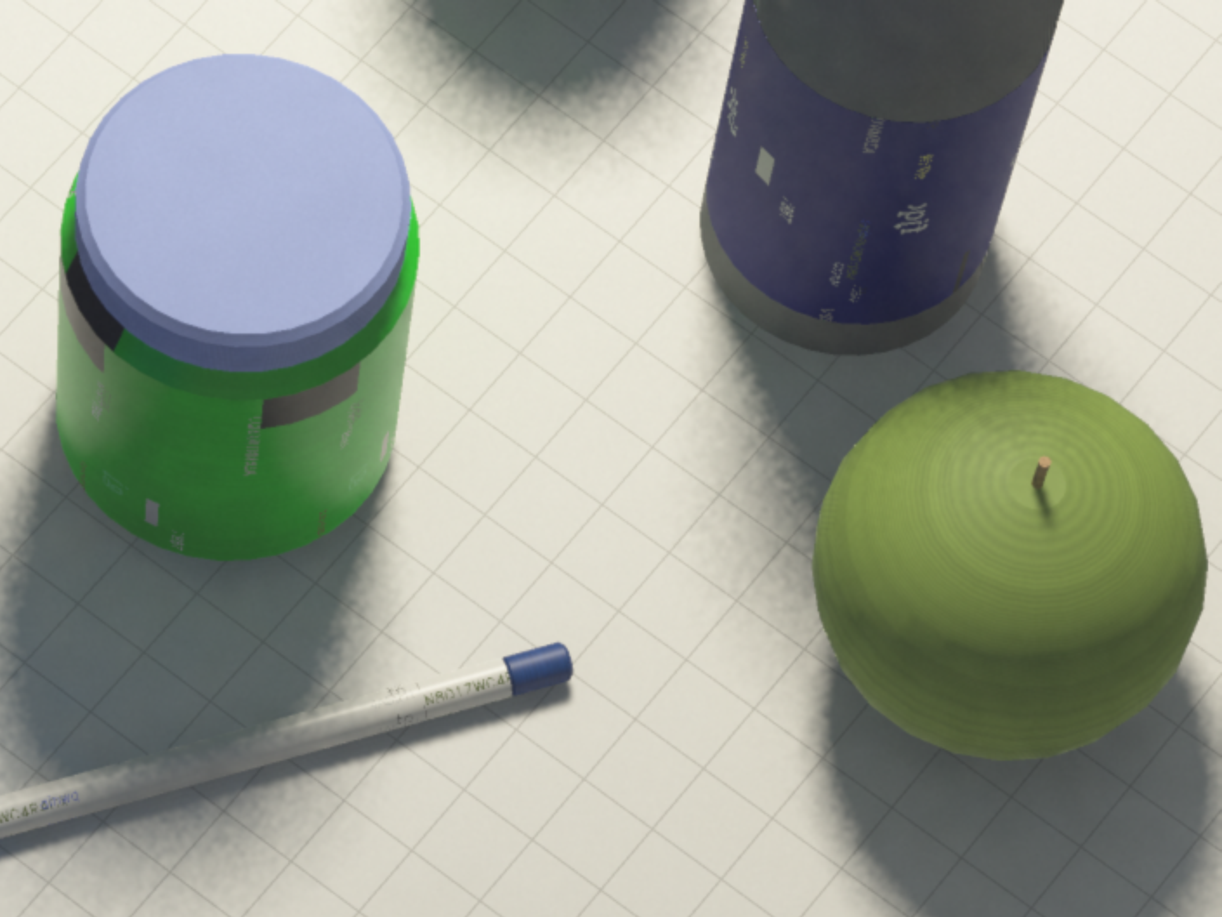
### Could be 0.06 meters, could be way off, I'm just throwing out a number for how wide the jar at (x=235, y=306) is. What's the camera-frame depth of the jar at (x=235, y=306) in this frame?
1.28 meters

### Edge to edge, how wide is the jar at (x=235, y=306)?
0.07 meters

